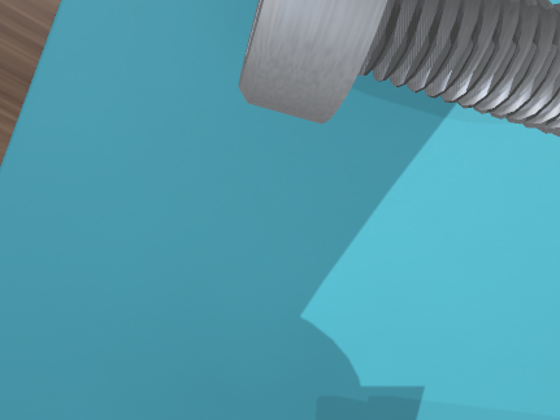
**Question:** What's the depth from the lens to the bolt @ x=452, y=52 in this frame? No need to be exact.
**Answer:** Approx. 6 centimetres.

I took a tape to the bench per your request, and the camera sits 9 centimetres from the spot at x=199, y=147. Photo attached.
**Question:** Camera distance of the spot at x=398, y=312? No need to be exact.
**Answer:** Approx. 11 centimetres.

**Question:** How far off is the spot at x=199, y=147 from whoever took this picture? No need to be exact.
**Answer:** 9 centimetres.

